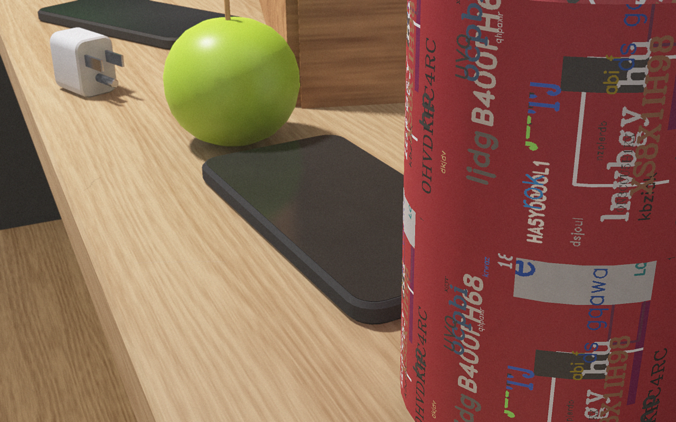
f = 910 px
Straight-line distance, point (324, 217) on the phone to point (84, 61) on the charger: 0.217 m.
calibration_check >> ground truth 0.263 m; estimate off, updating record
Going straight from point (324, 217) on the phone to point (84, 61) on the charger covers 0.263 m.
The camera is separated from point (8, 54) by 0.717 m.
